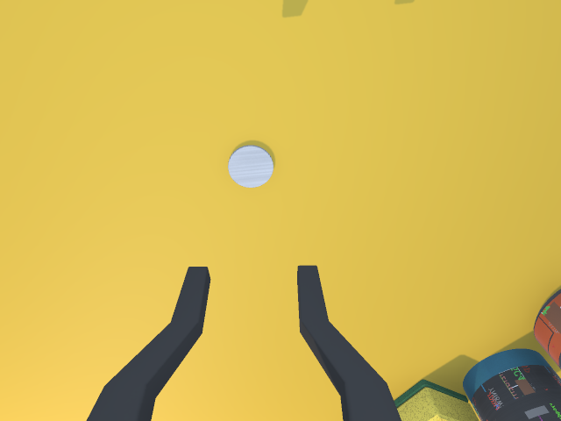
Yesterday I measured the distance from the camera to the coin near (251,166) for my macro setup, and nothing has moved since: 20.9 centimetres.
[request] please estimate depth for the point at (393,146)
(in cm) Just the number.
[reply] 21.2
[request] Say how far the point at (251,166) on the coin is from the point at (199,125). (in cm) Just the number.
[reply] 3.6
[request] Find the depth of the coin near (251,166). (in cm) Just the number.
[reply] 20.9
